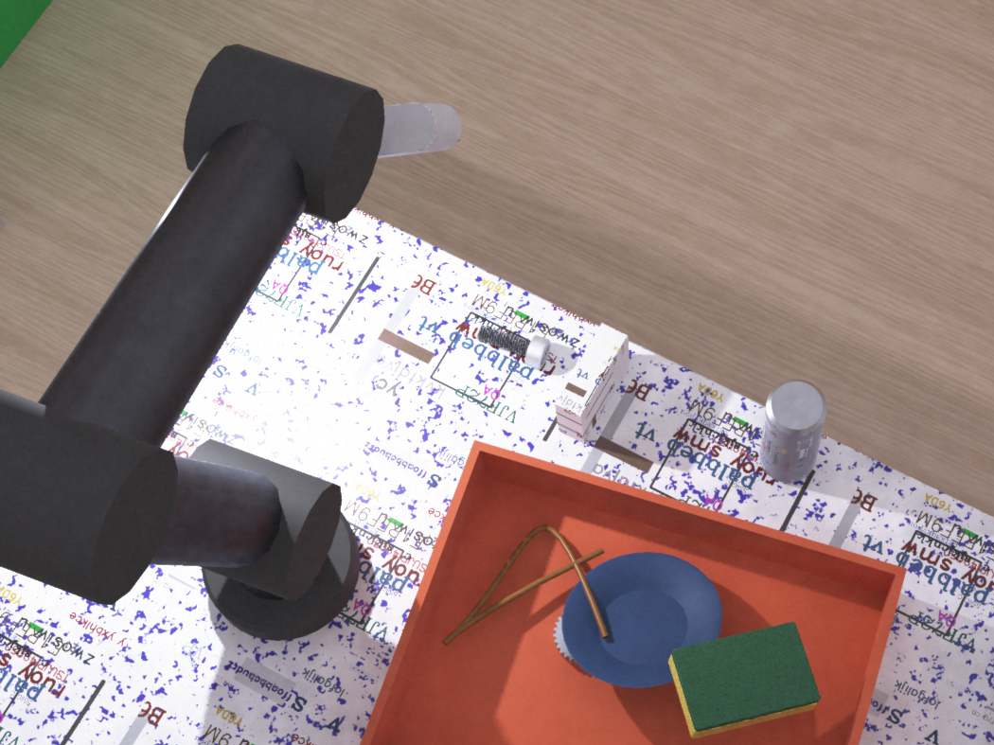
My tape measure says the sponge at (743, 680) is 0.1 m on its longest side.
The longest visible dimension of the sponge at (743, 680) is 0.1 m.
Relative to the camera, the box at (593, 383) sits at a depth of 1.45 m.
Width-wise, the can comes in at 0.04 m.
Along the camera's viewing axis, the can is 1.38 m out.
